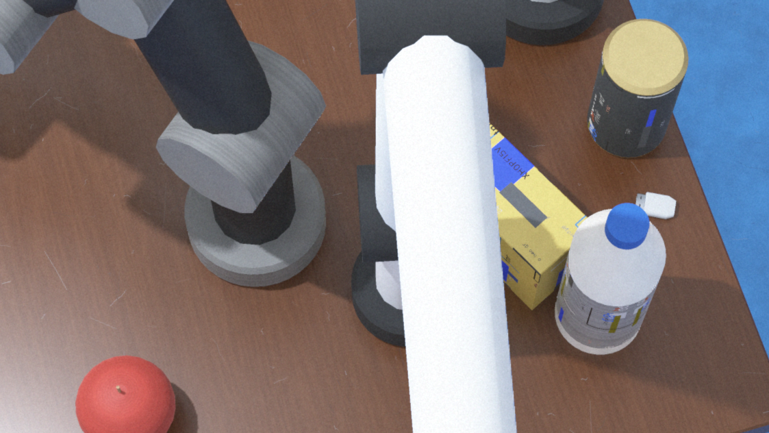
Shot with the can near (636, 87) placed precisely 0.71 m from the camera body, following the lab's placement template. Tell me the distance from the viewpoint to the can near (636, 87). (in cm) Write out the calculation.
Distance from the camera ≈ 71.0 cm (your figure)
There's nothing to calculate: the depth is 71.0 cm.
